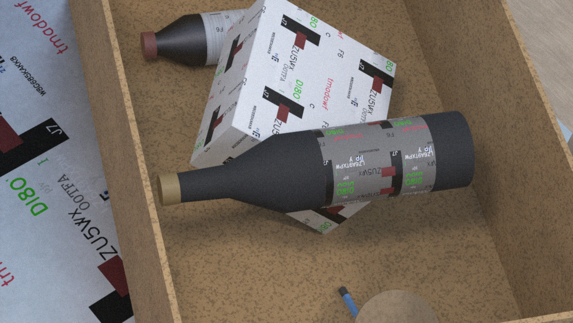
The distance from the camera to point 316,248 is 1.46 meters.
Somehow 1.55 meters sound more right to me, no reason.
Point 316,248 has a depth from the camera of 1.46 meters.
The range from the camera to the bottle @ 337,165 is 1.31 meters.
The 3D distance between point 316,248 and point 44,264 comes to 0.28 meters.
